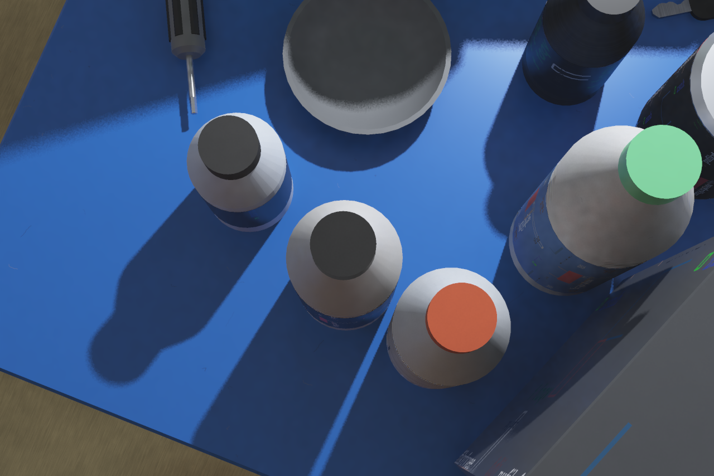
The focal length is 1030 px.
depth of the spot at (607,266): 18.9 inches.
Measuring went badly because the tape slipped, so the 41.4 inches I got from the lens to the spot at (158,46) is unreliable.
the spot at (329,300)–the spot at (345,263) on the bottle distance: 1.5 inches.
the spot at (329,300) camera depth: 19.5 inches.
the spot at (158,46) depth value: 24.8 inches.
